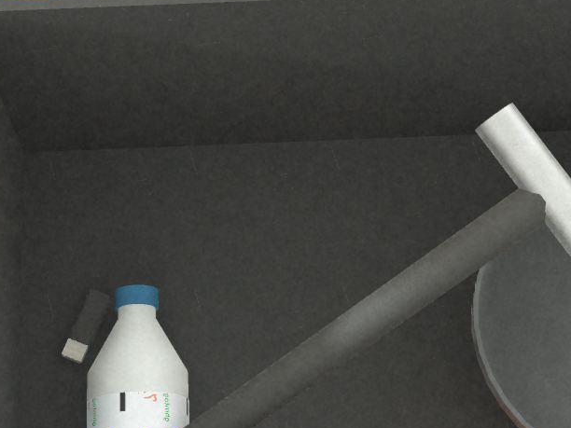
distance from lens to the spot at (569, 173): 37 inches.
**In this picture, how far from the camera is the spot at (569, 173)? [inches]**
37

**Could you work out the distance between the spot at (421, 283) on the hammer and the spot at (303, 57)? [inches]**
6.8

